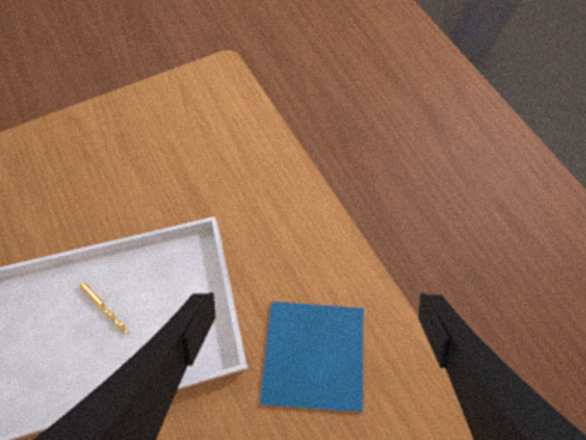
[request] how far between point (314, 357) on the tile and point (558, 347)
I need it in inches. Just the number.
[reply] 9.3
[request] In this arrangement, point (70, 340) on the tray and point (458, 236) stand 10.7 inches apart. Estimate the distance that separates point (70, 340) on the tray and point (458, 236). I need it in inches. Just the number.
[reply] 10.7
